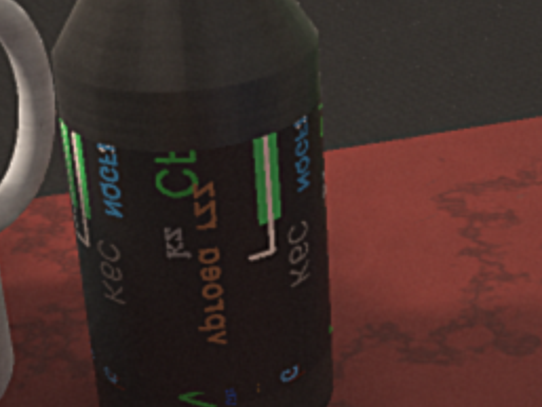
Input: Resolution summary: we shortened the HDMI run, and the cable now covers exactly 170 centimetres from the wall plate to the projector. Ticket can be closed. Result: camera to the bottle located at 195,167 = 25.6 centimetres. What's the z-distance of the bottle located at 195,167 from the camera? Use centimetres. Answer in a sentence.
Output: It's 25.6 centimetres away.
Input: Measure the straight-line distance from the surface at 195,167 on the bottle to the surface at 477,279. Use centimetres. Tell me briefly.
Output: Straight line: 12.5 centimetres.
